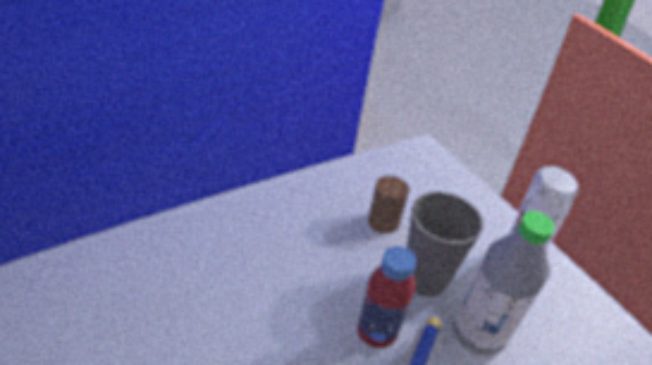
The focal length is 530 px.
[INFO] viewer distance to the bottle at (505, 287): 45.3 centimetres
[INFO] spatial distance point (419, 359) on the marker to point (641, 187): 60.7 centimetres
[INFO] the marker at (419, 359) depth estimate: 49.4 centimetres
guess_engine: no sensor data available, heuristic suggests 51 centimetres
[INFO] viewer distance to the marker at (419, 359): 49.4 centimetres
